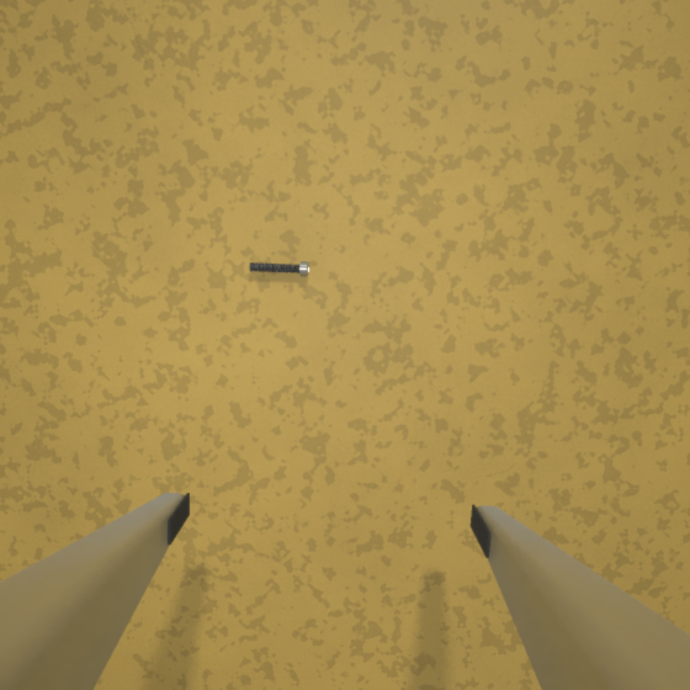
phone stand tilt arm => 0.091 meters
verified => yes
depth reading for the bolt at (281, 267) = 0.15 meters
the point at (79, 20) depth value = 0.146 meters
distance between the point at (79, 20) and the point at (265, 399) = 0.129 meters
